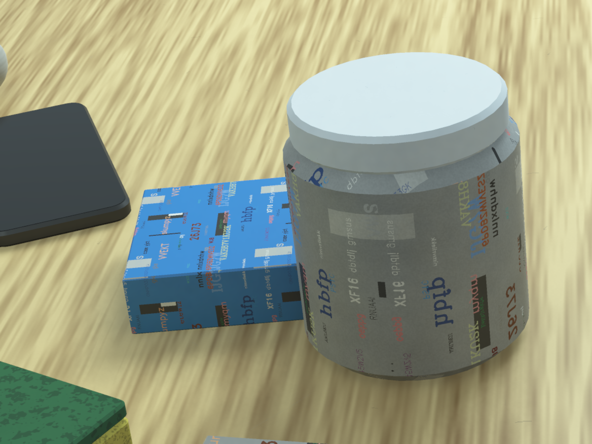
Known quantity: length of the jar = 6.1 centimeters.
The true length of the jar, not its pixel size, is 6.1 centimeters.
